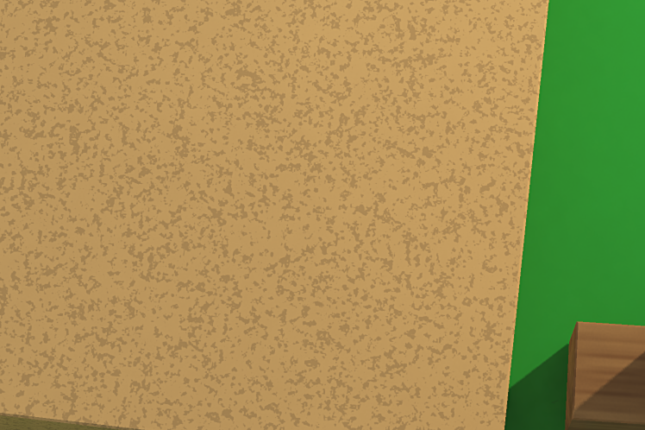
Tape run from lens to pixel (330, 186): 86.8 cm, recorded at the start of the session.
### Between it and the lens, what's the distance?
86.8 cm from the camera.

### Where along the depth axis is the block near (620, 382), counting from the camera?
85.5 cm.

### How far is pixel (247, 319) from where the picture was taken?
It's 85.6 cm away.

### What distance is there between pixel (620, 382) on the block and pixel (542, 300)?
I get 5.8 cm.

